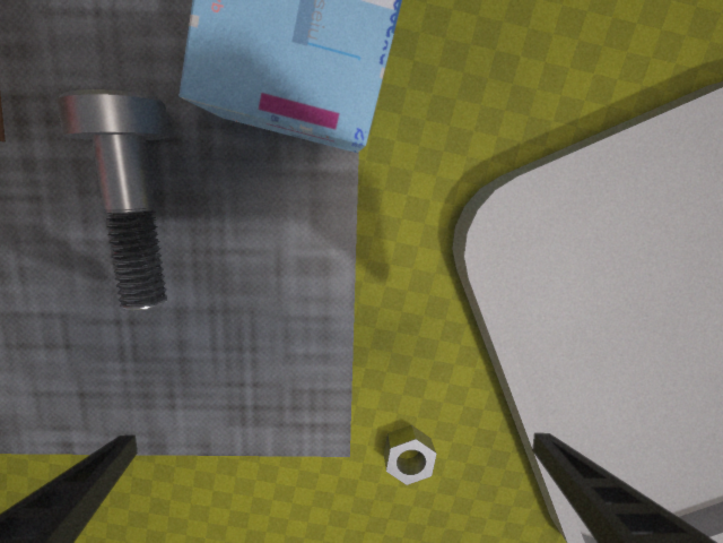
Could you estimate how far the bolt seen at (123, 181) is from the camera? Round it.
Roughly 12 cm.
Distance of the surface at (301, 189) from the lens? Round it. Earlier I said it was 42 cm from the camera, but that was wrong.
The depth is 15 cm.
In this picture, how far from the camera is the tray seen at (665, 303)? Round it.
Roughly 17 cm from the viewpoint.
